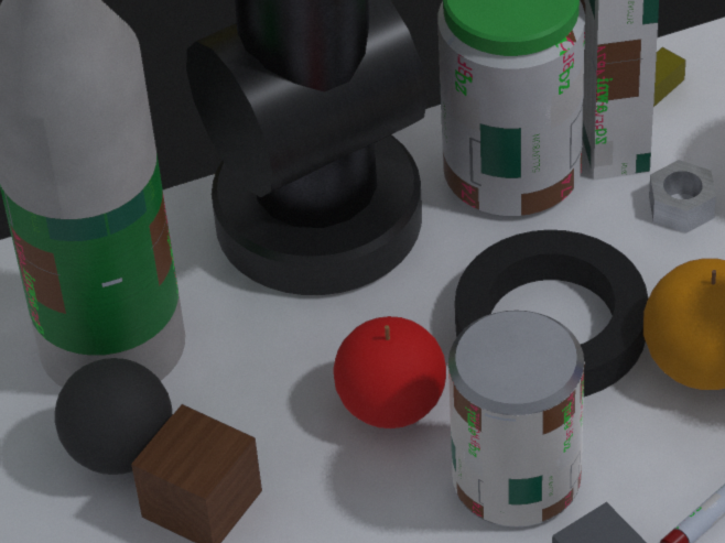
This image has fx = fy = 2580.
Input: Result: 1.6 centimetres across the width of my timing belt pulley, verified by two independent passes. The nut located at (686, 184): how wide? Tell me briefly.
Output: About 4 centimetres across.
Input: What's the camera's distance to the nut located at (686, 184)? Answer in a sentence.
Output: It's 162 centimetres away.
